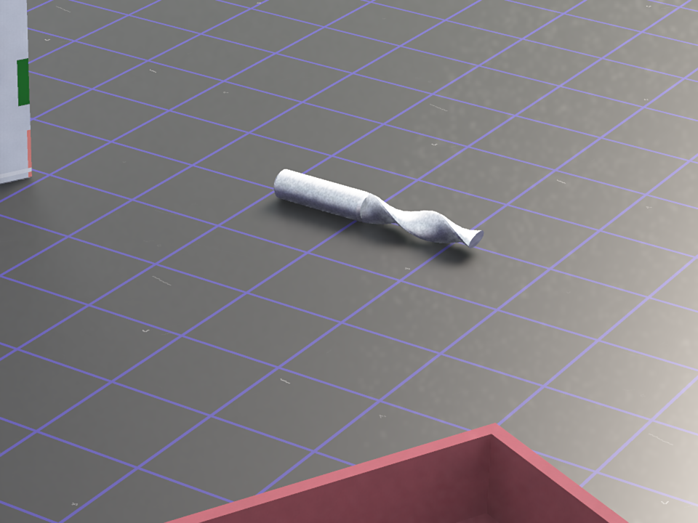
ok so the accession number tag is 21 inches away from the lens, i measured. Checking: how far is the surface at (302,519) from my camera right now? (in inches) Approx. 30 inches
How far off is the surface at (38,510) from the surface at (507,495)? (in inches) Approx. 5.9 inches
